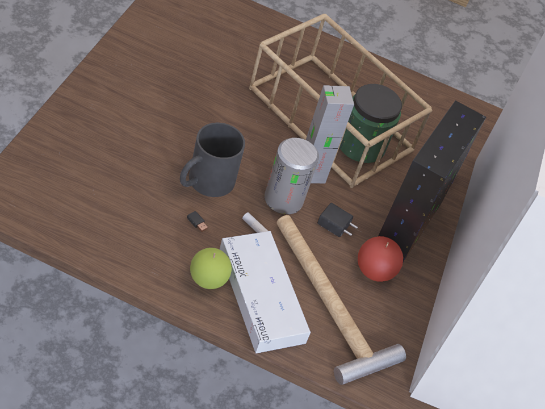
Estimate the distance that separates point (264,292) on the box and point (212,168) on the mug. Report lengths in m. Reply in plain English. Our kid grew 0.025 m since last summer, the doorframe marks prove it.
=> Looks like 0.22 m.
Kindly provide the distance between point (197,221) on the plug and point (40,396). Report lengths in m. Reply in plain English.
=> It comes to 0.67 m.
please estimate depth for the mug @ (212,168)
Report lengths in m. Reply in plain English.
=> Approximately 1.57 m.
